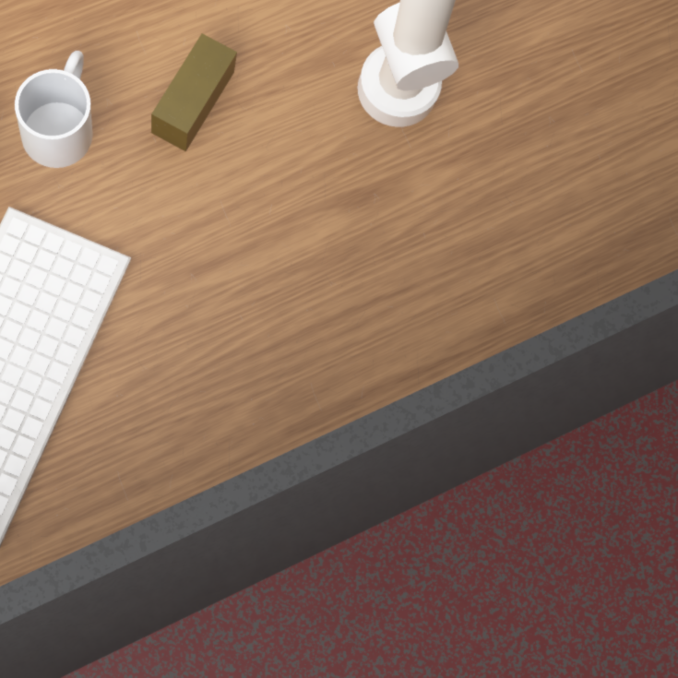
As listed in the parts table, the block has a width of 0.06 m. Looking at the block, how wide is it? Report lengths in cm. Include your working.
Physical size ~ 6.0 cm (your figure)
There's nothing to calculate: the width is 6.0 cm.
